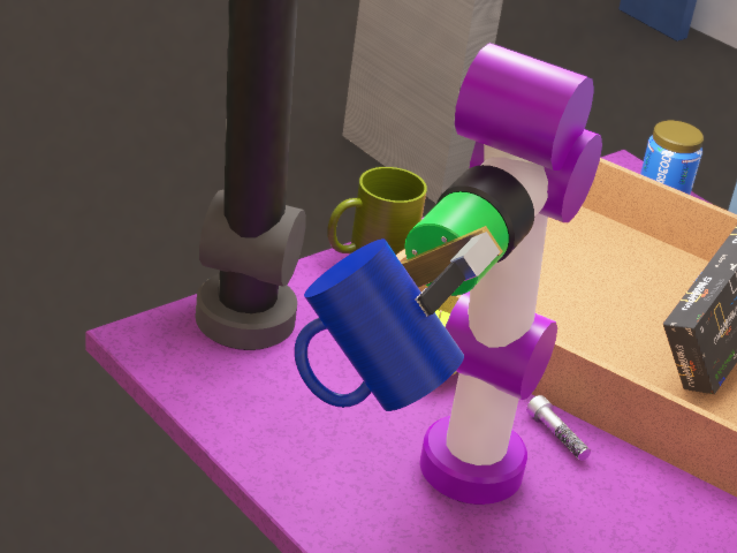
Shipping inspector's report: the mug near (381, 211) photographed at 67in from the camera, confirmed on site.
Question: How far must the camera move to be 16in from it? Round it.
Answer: 51in

